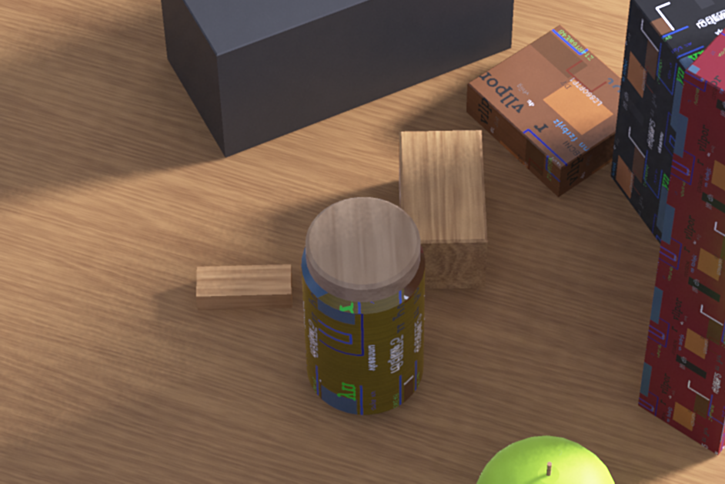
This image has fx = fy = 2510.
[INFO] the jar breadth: 0.2 feet
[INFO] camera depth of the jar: 4.3 feet
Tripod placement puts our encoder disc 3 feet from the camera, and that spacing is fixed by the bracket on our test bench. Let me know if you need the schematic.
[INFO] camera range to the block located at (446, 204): 4.7 feet
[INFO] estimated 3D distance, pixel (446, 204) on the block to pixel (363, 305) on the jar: 0.4 feet
